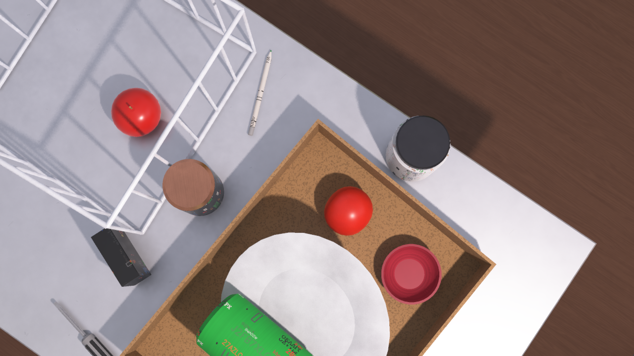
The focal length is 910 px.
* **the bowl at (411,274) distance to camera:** 49 in
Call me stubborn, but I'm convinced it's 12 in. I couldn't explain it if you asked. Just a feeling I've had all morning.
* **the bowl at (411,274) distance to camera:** 49 in
